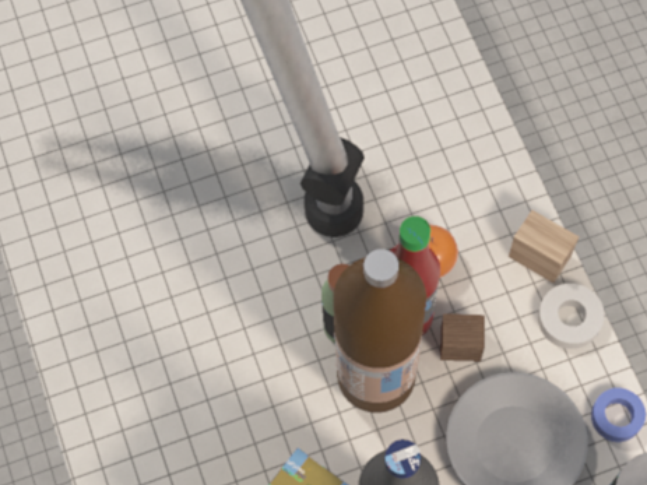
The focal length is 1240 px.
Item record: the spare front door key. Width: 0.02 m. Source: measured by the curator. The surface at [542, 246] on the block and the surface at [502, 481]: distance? Approximately 0.26 m.
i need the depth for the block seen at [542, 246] Approximately 1.37 m.
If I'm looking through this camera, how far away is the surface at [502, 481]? Approximately 1.32 m.
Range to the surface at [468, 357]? Approximately 1.37 m.
